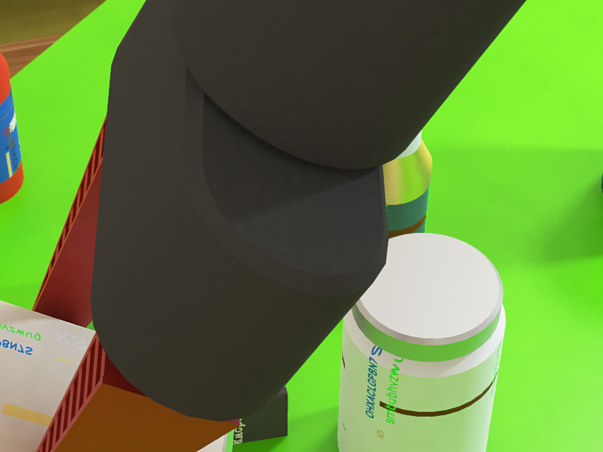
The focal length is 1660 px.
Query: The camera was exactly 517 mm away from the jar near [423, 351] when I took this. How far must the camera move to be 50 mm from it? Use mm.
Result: 467 mm.
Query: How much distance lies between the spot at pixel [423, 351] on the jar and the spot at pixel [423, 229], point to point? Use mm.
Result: 130 mm.
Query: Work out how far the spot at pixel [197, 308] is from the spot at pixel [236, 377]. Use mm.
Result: 17 mm.
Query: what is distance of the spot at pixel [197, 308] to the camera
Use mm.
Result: 283 mm.
